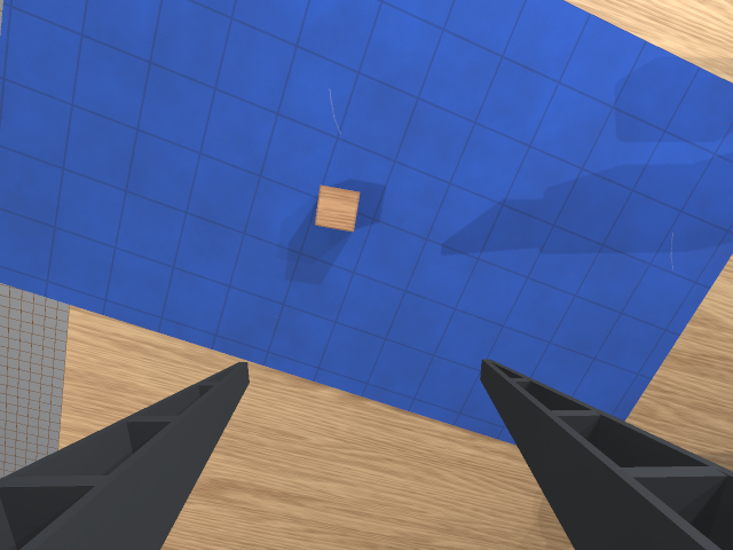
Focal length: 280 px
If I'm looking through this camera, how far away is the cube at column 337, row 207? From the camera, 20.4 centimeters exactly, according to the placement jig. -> 20.4 centimeters
